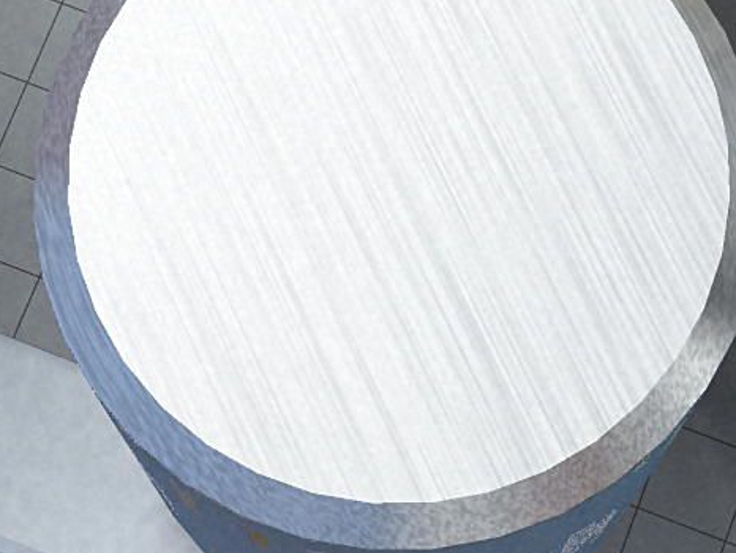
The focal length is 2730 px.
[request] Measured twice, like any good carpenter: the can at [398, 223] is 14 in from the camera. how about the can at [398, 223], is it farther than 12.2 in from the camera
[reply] Yes.
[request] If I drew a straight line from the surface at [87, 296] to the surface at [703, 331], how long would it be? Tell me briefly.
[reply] It comes to 3.1 in.
